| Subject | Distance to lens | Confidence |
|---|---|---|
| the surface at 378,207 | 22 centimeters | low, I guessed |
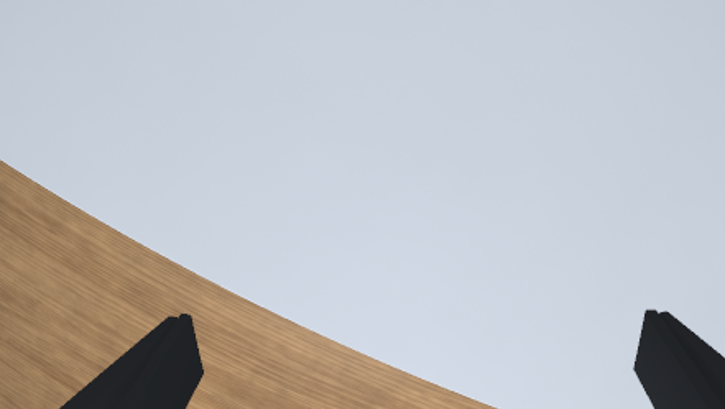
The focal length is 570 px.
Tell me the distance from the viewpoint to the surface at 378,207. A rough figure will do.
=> 17 centimeters
